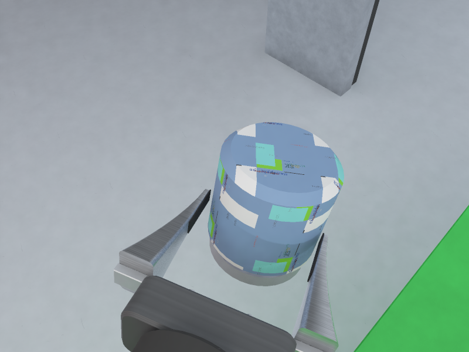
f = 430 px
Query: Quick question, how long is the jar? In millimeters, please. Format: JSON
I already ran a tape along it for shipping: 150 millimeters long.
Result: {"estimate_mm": 150}
